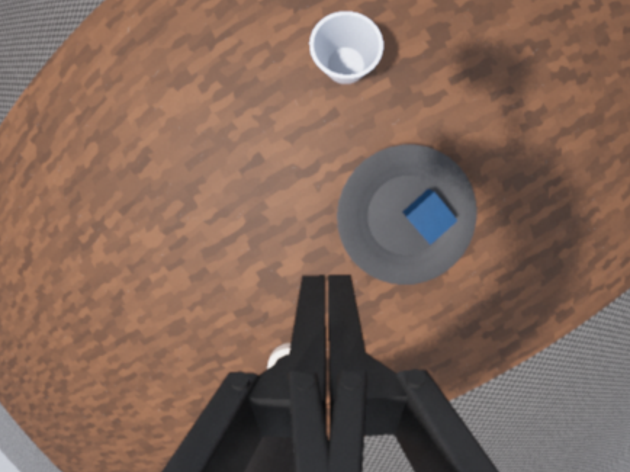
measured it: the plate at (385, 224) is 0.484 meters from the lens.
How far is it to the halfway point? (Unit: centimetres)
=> 24.2
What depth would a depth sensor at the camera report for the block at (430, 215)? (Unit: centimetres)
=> 43.9
